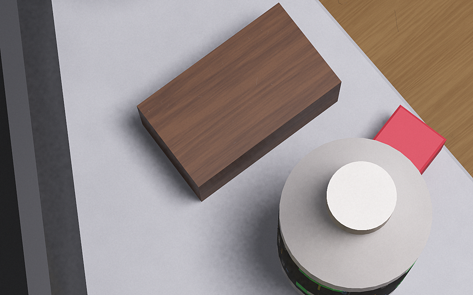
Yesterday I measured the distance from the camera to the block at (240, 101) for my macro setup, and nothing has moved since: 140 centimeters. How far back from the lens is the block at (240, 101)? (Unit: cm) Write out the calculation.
Distance ≈ 140.0 cm, as given
No estimate is needed, so the answer is 140.0 cm.
